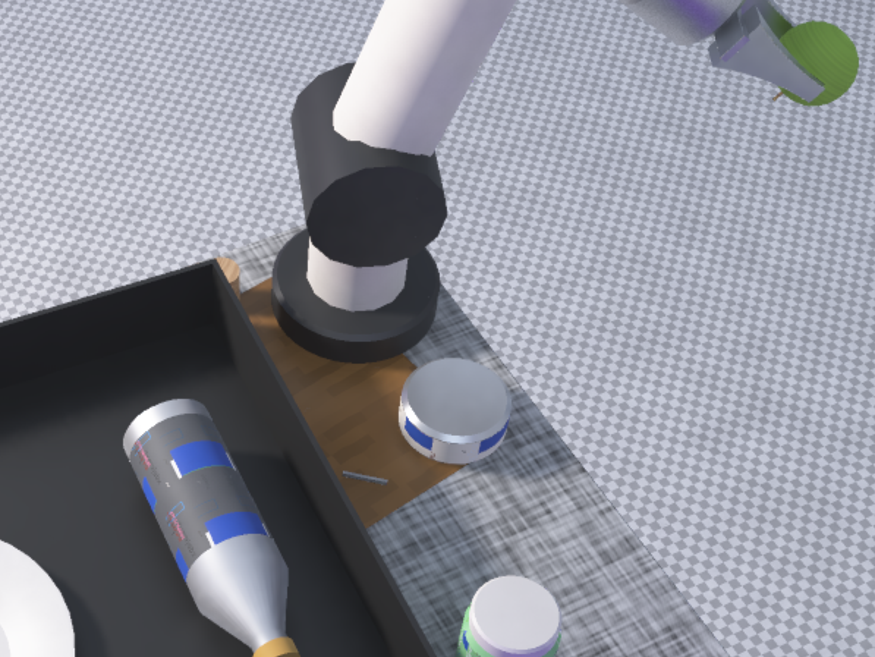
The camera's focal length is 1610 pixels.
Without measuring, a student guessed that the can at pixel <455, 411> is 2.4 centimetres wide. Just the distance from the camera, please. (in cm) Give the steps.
Actual size ≈ 8.4 cm
Endpoints: (400, 400), (508, 421)
Size in pixels = √((508 - 400)² + (421 - 400)²) = 110 px
Distance = focal length · actual size / size in pixels = 1610 · 8.4 / 110 = 122.9 cm
